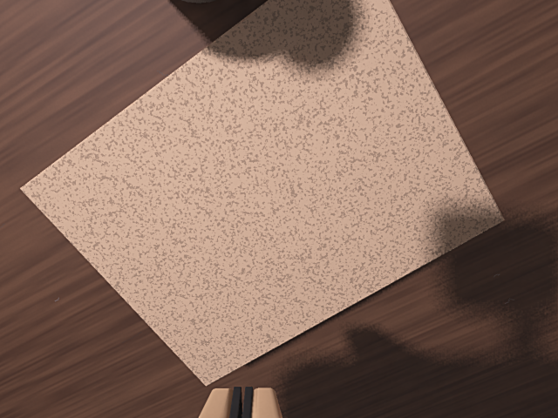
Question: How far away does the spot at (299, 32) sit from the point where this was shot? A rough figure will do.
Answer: Its depth is about 16 centimeters.

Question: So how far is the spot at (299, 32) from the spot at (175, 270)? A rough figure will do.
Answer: I get 12 centimeters.

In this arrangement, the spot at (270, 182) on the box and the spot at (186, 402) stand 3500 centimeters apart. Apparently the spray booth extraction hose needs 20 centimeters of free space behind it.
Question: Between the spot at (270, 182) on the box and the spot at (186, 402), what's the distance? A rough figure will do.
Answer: About 20 centimeters, going by the photo. Is 3500 centimeters a typo?

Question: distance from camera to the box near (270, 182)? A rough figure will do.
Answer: About 18 centimeters.

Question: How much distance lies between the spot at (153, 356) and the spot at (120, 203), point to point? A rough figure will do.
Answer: Around 14 centimeters.

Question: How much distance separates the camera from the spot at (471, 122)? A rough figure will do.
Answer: It's 22 centimeters away.

